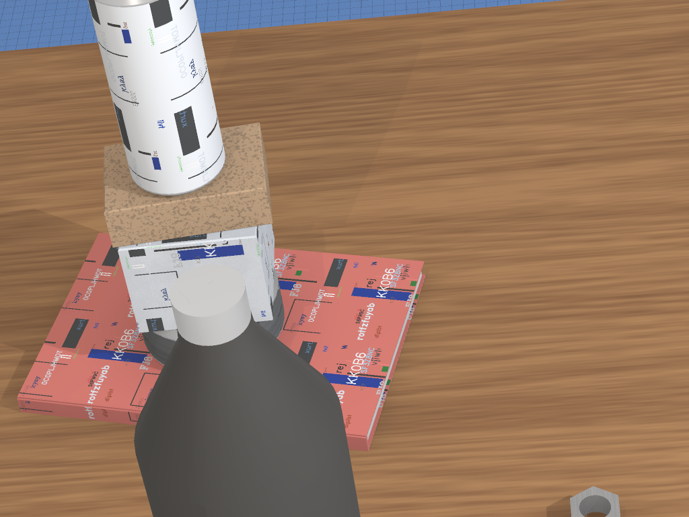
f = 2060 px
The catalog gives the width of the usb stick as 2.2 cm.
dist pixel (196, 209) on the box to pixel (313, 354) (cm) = 12.9
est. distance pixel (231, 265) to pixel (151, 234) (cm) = 4.8
